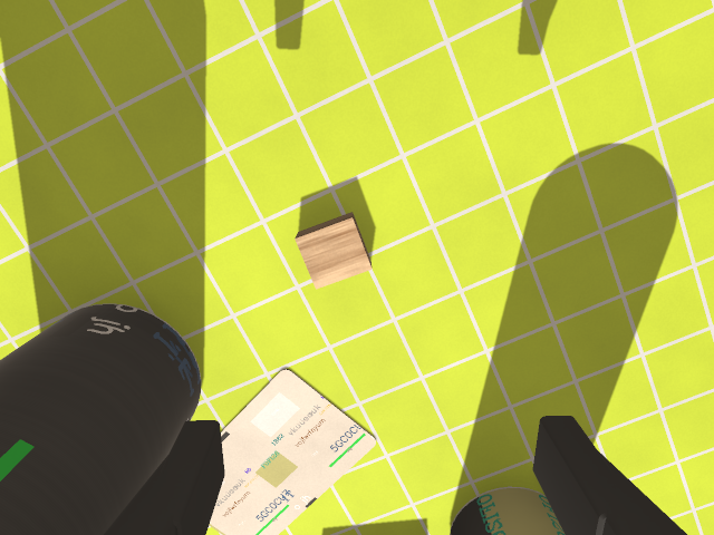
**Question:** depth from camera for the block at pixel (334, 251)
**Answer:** approximately 18 cm

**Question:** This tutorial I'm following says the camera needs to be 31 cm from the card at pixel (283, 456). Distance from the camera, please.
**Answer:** approximately 21.8 cm

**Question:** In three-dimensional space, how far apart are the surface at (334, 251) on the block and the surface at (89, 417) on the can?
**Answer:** approximately 9.2 cm

